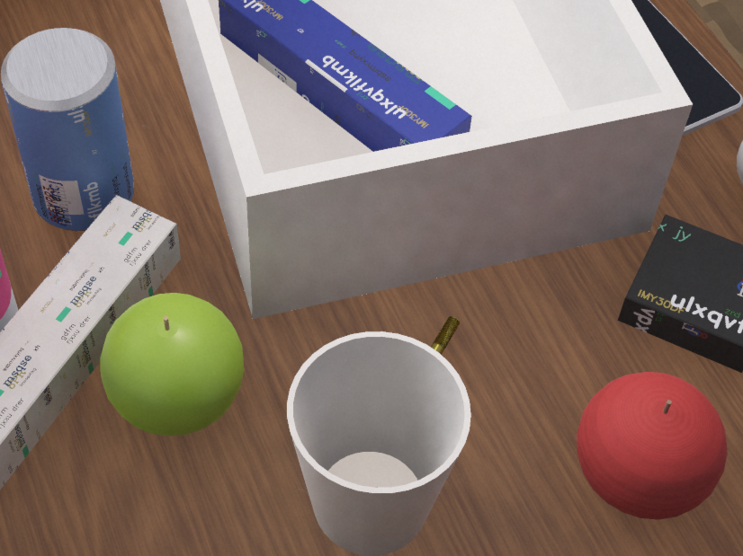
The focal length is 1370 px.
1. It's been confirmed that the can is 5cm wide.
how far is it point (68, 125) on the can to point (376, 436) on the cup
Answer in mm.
Straight line: 193 mm.
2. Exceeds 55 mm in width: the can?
no
